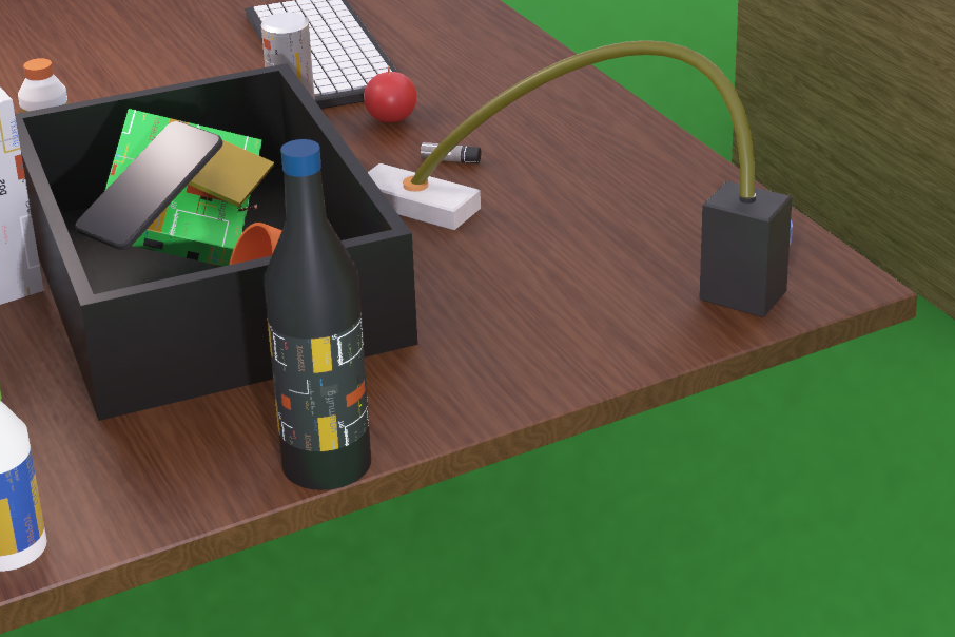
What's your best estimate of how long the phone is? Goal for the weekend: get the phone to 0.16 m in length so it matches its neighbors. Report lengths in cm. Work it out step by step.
Distance from the camera ≈ 179.3 cm
Edges: (98, 239), (202, 129)
Size in pixels = sqrt((202 - 98)^2 + (239 - 129)^2) = 151 px
Focal length ≈ 1870 px
True size = distance from the camera * size in pixels / focal length = 179.3 * 151 / 1870 = 14.5 cm
